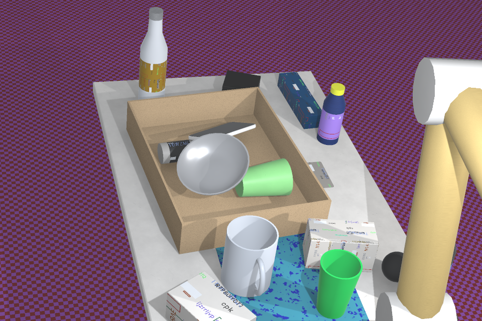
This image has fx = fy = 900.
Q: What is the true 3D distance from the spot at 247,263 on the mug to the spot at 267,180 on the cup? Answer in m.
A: 0.26 m
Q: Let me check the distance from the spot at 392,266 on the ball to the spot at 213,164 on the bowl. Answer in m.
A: 0.41 m
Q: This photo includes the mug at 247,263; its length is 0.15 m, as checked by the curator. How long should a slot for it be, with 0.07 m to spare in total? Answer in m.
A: 0.22 m
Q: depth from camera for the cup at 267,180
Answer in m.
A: 1.84 m
